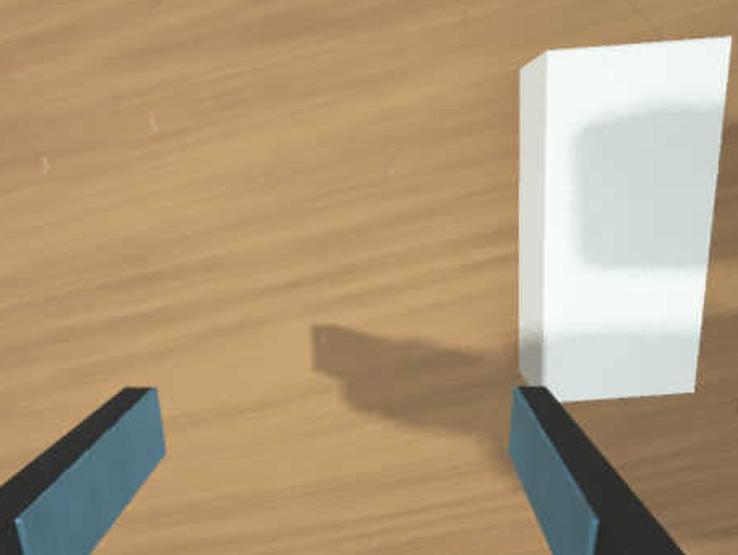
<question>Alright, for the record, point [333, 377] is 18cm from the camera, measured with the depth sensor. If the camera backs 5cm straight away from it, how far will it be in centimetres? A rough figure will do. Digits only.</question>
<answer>23</answer>
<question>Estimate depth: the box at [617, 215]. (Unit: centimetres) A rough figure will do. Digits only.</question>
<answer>13</answer>
